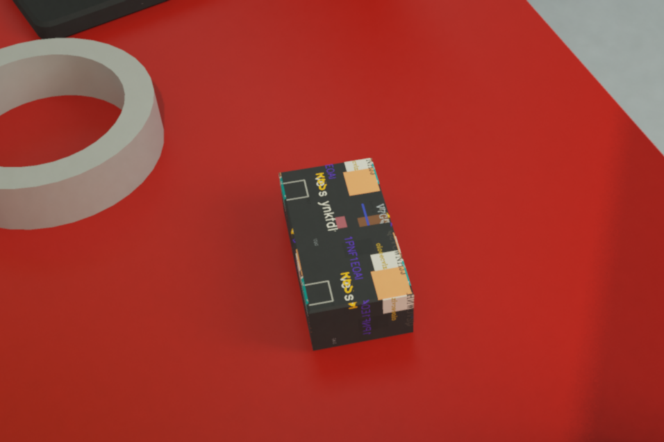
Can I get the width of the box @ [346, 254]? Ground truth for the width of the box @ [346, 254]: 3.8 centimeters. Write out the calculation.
True size ≈ 3.8 cm (your figure)
No estimate is needed, so the answer is 3.8 cm.
